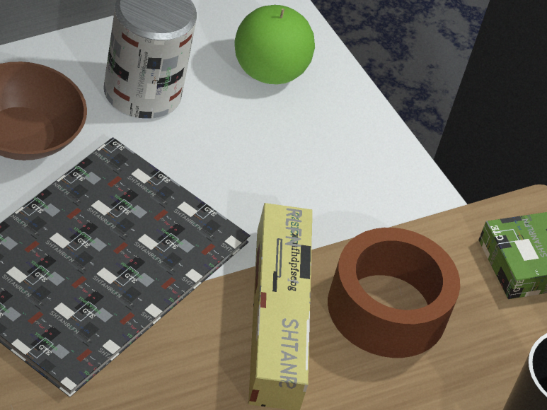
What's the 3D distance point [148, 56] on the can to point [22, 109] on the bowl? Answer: 0.13 m
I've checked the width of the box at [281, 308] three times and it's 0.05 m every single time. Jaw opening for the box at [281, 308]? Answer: 0.05 m
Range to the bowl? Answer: 1.81 m
